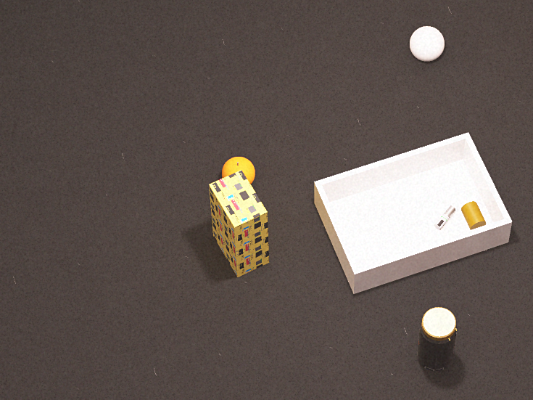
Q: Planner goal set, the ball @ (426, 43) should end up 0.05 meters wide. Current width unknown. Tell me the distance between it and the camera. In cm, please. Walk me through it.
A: True size ≈ 6.4 cm
Edge pixels: (414, 56), (439, 31)
Size in pixels = √((439 − 414)² + (56 − 31)²) = 35 px
Focal length ≈ 1930 px
Depth = focal length × true size ÷ size in pixels = 1930 × 6.4 ÷ 35 = 352.9 cm
